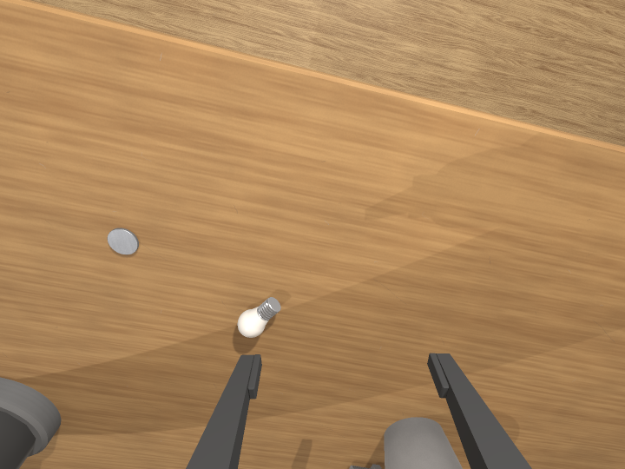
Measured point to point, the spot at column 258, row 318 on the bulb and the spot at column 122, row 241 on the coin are 10 centimeters apart.
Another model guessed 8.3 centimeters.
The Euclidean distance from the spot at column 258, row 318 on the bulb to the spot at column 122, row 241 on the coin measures 10 centimeters.
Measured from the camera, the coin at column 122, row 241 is 20.9 centimeters away.
